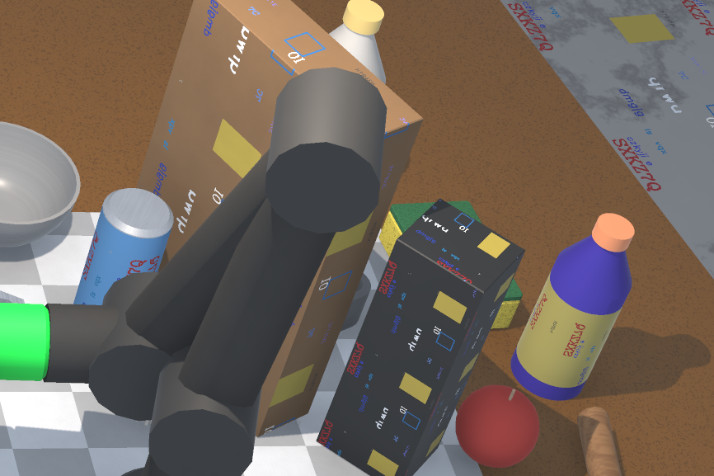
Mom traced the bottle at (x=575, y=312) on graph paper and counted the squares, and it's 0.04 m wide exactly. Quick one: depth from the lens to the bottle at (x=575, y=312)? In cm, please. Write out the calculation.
True span ≈ 4.0 cm (from the question)
Opposite edges: (543, 288), (614, 322)
Span in pixels = √((614 - 543)² + (322 - 288)²) = 79 px
Focal length ≈ 2670 px
Depth = focal length · true span / span in pixels = 2670 · 4.0 / 79 = 135.2 cm
